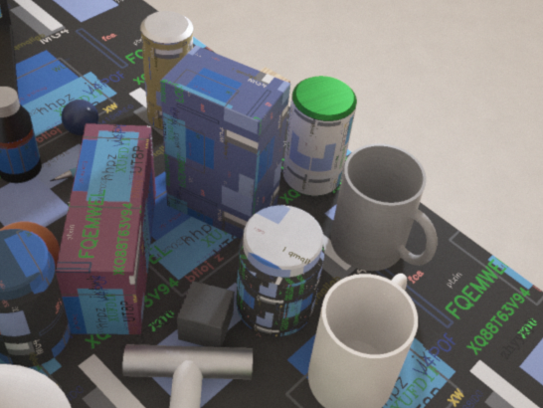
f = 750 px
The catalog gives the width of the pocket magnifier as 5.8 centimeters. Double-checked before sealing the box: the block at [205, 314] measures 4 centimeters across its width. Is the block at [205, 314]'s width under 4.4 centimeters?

yes

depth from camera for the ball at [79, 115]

69.7 centimeters

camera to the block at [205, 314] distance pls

56.8 centimeters

